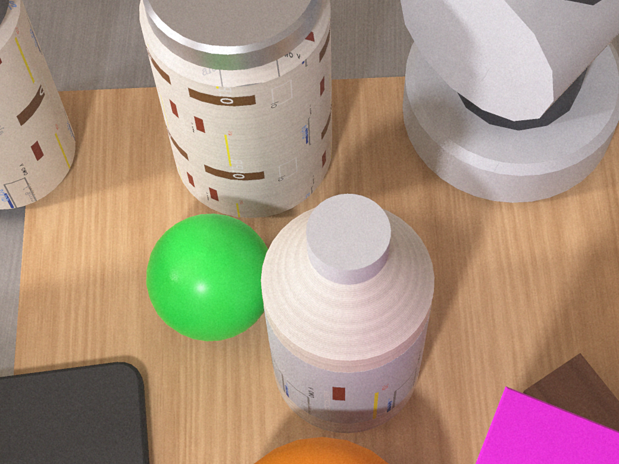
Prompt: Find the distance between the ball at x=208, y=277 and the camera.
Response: About 0.504 m.

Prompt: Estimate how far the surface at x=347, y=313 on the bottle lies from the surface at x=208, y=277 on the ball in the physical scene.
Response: About 0.09 m.

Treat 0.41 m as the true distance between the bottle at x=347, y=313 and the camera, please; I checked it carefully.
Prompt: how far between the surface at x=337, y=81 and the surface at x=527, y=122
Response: About 0.102 m.

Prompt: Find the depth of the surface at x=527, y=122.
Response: About 0.518 m.

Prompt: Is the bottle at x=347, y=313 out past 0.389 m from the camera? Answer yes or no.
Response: Yes.

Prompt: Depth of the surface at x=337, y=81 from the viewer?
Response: About 0.575 m.

